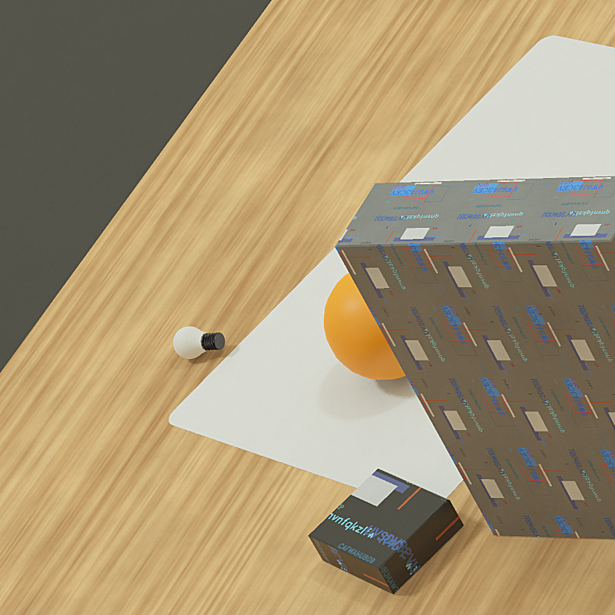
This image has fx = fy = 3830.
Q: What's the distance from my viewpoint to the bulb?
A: Approximately 2.58 m
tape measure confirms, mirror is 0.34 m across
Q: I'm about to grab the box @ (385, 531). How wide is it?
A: Approximately 0.07 m
